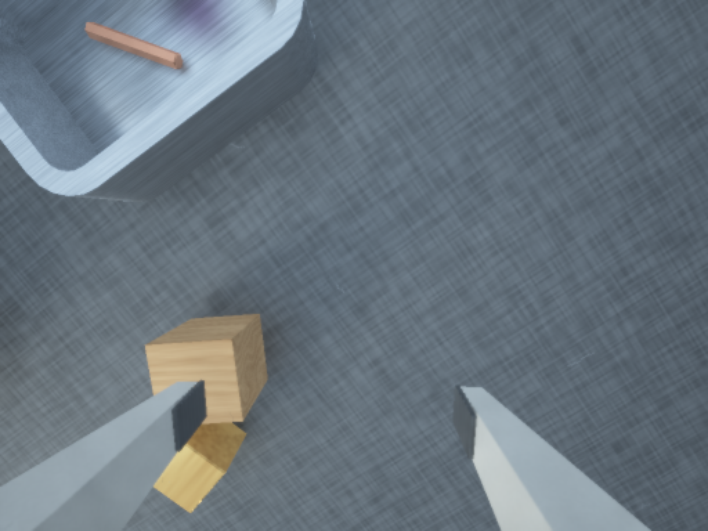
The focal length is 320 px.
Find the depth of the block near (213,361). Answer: 4.3 inches
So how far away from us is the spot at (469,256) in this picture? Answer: 5.2 inches
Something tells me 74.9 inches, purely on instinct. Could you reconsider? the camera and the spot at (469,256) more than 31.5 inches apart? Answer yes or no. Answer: no
